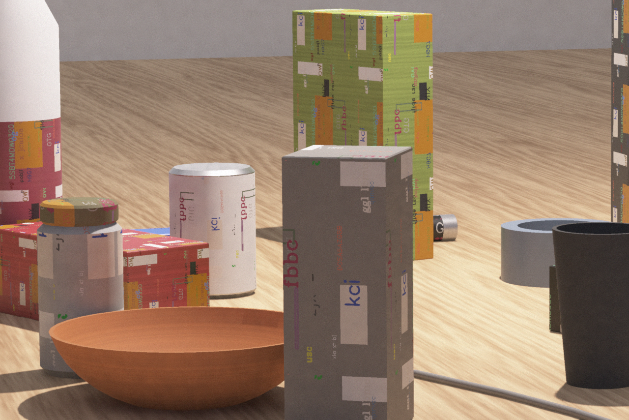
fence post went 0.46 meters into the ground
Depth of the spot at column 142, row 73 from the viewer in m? 5 meters
